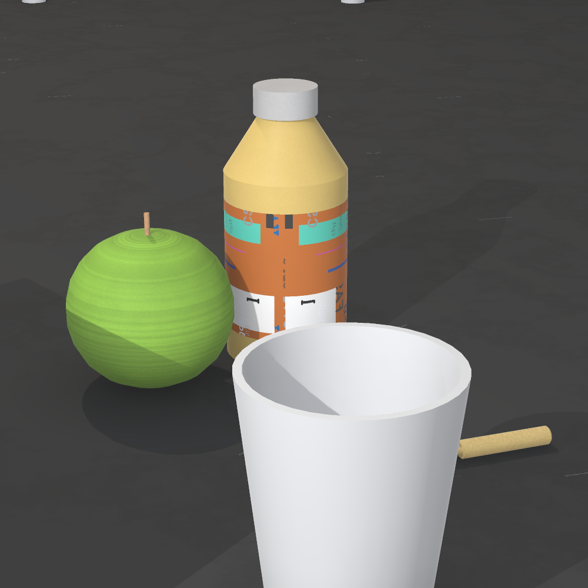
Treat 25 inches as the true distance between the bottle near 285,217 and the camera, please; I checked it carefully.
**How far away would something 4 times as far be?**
100 inches.

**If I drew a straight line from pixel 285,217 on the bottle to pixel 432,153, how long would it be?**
16.1 inches.

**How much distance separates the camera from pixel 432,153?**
40.3 inches.

